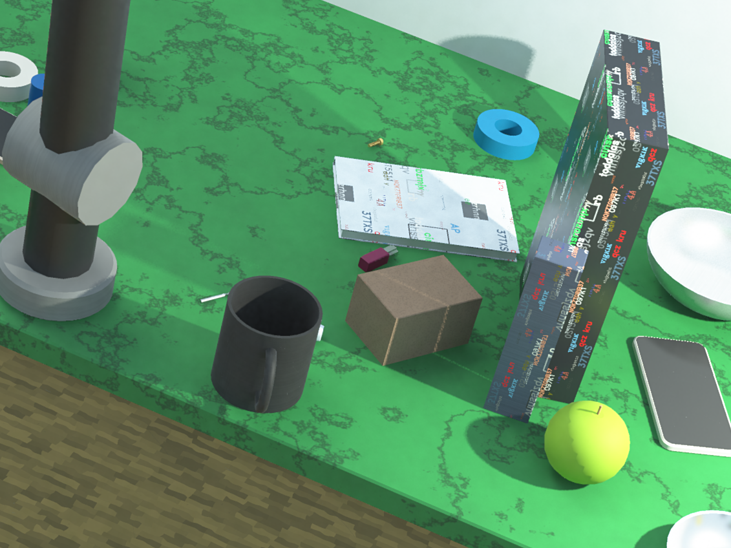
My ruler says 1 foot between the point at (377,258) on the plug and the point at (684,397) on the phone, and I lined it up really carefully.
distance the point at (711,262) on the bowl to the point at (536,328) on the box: 1.2 feet
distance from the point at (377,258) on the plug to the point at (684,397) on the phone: 1 foot
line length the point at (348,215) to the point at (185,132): 0.6 feet
